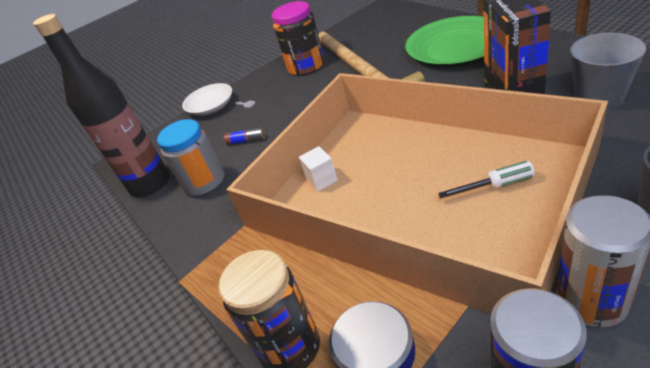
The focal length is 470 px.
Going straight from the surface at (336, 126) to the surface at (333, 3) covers 2.77 m.
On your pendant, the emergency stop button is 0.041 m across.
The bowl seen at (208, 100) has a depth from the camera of 1.001 m.
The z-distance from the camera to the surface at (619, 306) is 0.436 m.
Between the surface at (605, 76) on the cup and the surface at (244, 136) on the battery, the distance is 0.563 m.
